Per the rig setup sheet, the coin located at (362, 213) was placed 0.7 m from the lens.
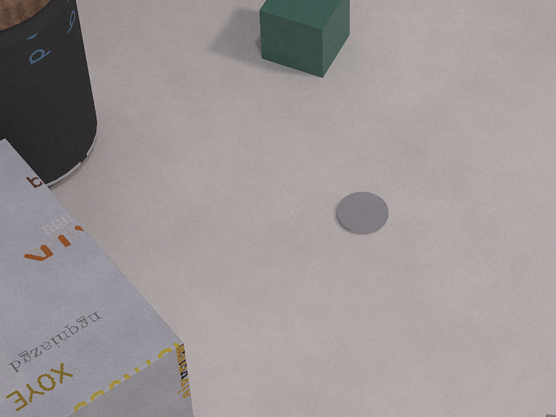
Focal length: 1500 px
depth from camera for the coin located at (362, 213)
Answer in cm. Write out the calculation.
Distance from the camera ≈ 70.0 cm, as given
Answer: 70.0 cm
